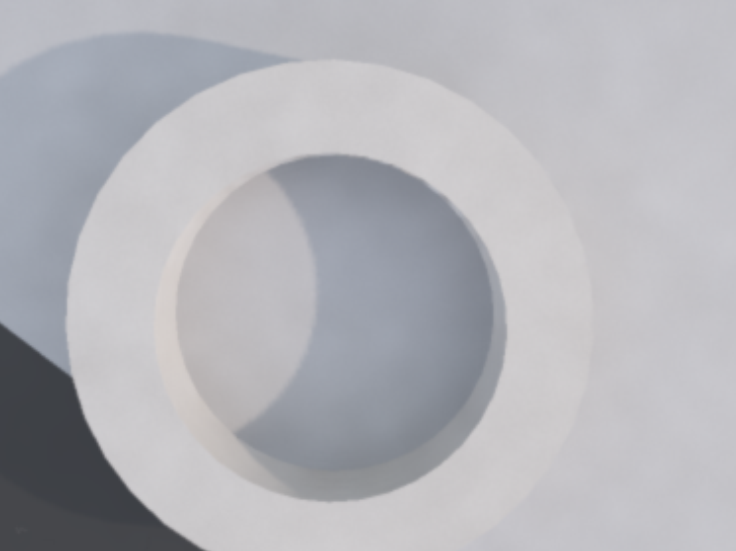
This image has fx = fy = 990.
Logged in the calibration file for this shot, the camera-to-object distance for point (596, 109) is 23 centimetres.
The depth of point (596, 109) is 23 centimetres.
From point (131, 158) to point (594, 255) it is 11 centimetres.
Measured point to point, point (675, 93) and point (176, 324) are 13 centimetres apart.
